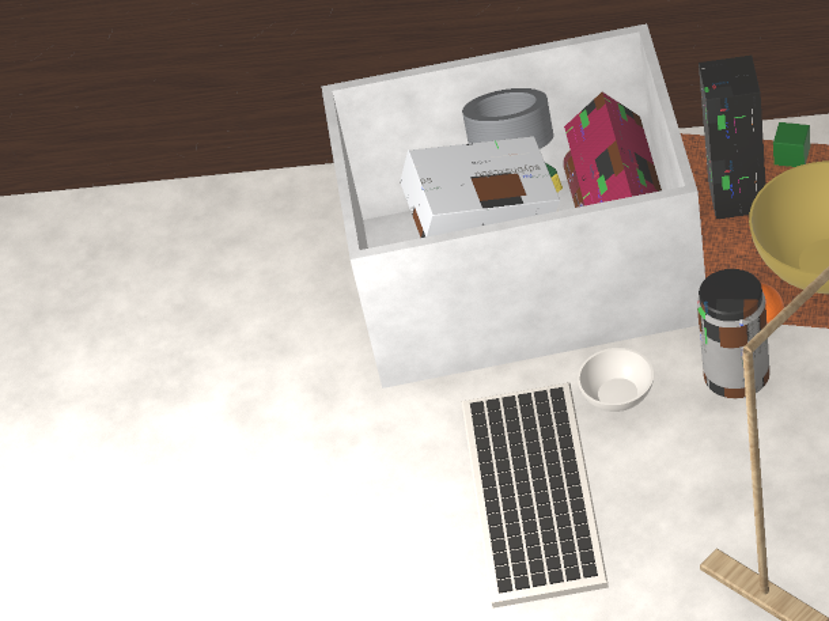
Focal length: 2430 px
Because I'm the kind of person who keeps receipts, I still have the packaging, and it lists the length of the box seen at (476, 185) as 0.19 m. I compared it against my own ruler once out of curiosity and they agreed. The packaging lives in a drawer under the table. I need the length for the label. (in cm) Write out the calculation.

Physical span ≈ 19.0 cm (your figure)
So the length is 19.0 cm.
